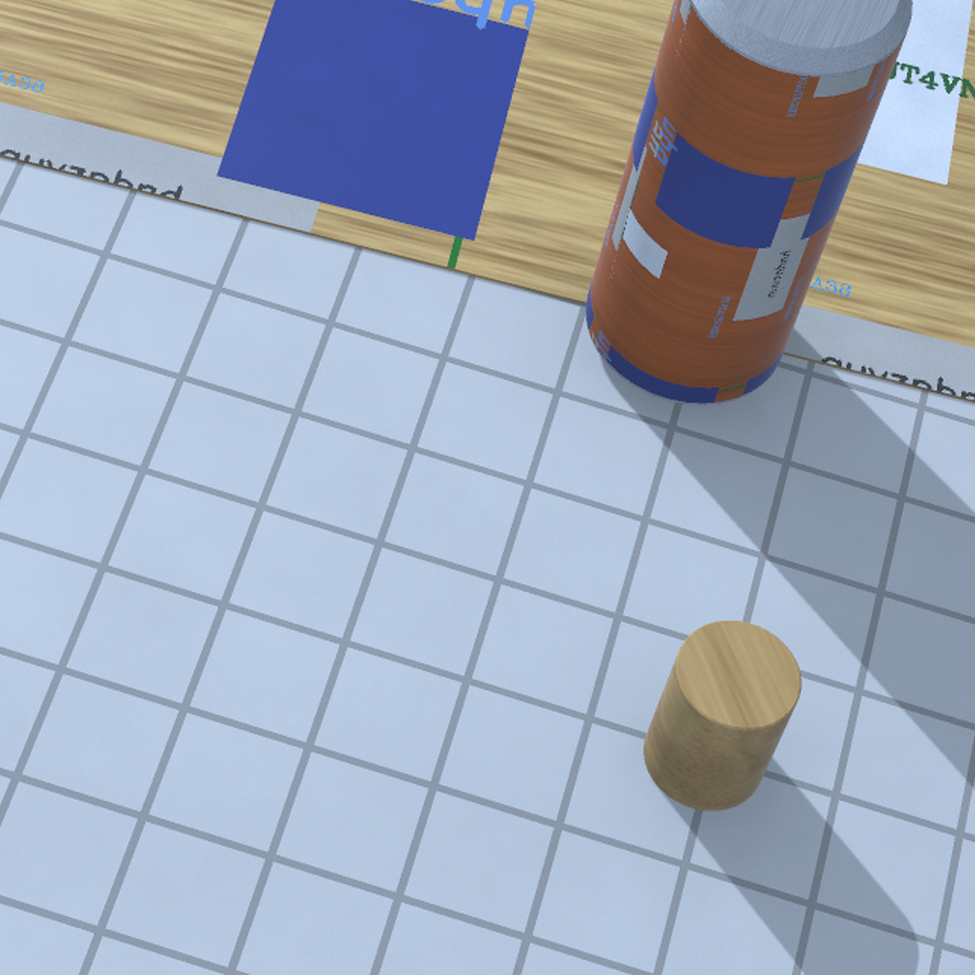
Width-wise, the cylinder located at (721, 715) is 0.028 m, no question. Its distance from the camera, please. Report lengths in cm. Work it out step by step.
Real span ≈ 2.8 cm (your figure)
Opposite edges: (663, 689), (777, 741)
Span in the image = sqrt((777 - 663)^2 + (741 - 689)^2) = 125 px
Focal length ≈ 3110 px
Distance = focal length * real span / span in the image = 3110 * 2.8 / 125 = 69.7 cm
